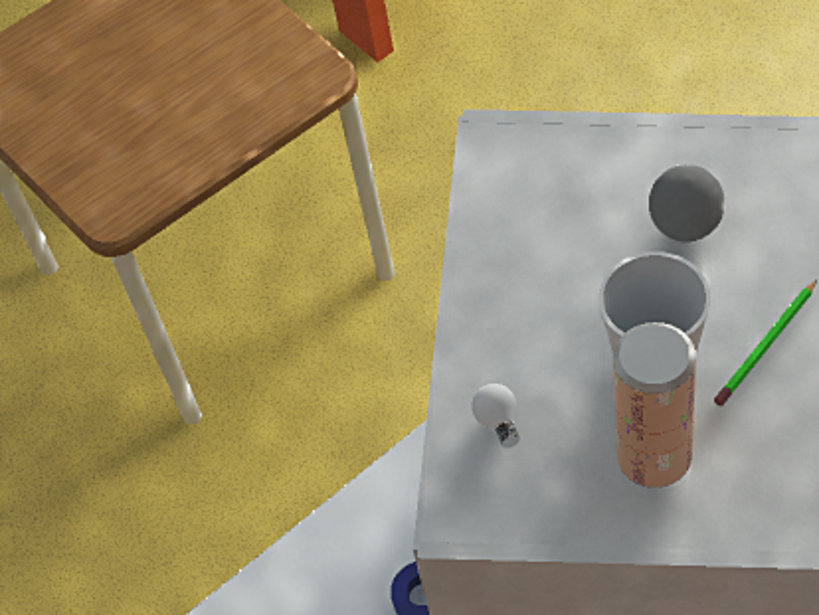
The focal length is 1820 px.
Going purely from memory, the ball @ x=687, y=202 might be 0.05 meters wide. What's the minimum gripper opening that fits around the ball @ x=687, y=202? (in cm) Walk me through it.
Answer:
Depth ≈ 132.8 cm
Endpoints: (649, 202), (723, 202)
Span in pixels = 723 - 649 = 74 px
Real span = depth · span in pixels / focal length = 132.8 · 74 / 1820 = 5.4 cm
